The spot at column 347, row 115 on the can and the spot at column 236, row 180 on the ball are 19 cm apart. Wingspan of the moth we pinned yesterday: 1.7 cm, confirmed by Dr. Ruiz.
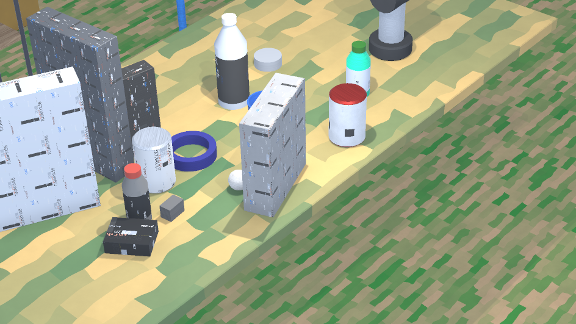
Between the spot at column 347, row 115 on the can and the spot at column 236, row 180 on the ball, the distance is 19 cm.
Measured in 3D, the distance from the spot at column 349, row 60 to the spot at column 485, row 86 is 98 cm.
